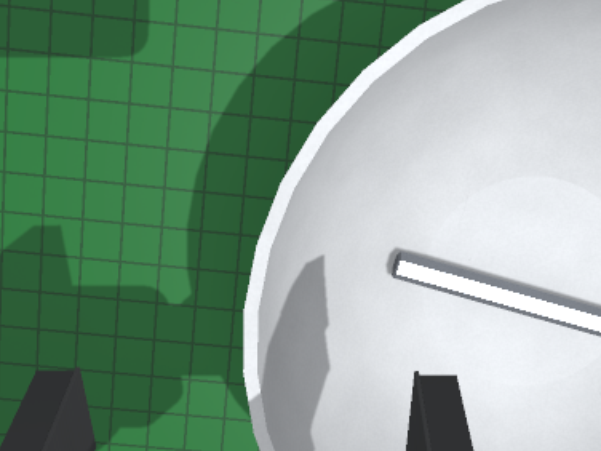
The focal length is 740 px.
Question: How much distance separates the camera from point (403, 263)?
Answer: 0.209 m.

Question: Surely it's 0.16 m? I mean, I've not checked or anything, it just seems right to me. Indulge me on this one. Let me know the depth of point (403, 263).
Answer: 0.209 m.

